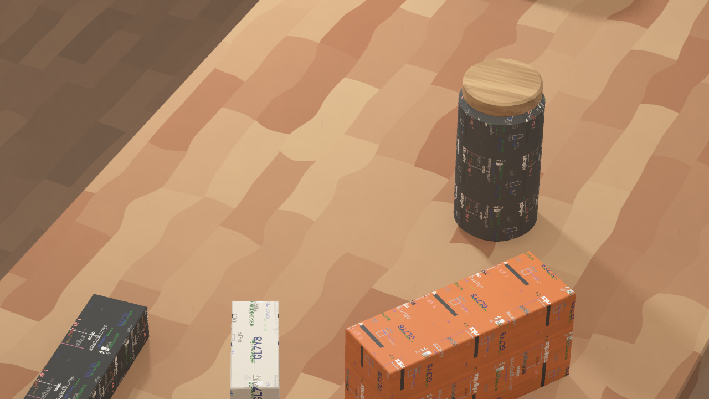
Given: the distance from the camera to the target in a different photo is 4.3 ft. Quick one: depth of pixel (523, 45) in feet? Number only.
8

